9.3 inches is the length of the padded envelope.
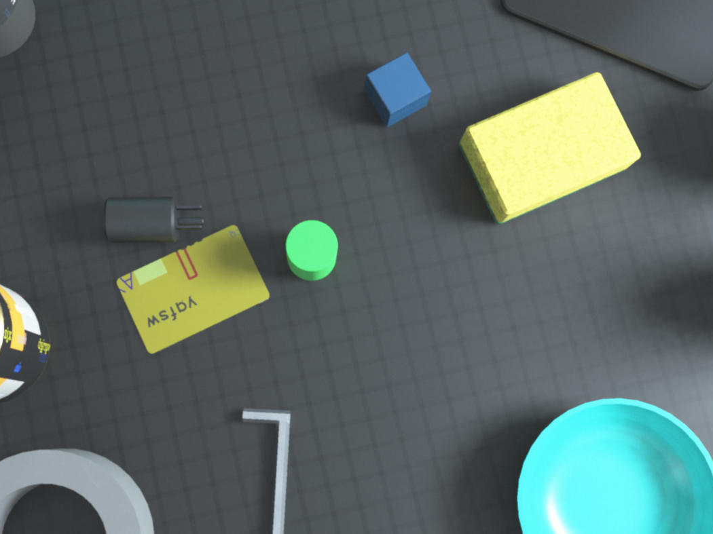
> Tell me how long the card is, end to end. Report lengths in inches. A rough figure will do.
~3 inches
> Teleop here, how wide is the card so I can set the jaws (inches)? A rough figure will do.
~2 inches
